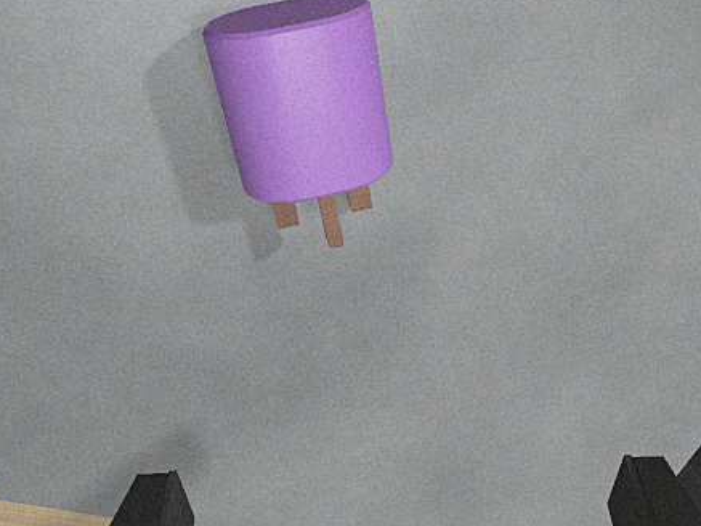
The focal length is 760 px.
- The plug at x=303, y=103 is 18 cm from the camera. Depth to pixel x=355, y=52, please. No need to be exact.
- That's 18 cm.
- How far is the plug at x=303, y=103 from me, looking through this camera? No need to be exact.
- Using the given value, 18 cm.
